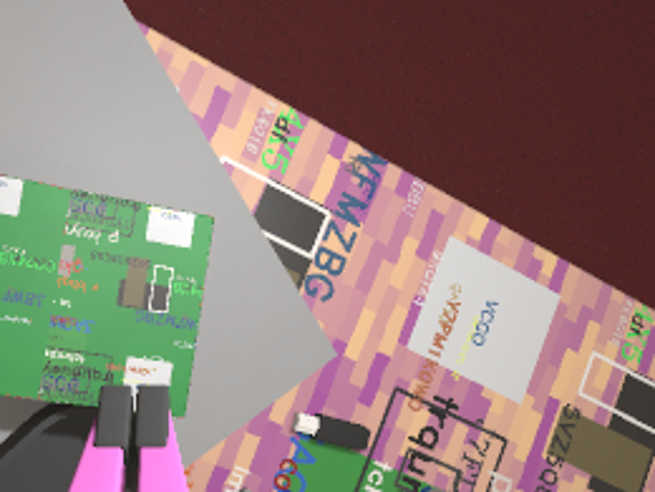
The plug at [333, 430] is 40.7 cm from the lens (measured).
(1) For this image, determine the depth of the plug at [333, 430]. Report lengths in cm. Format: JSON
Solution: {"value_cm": 40.7}
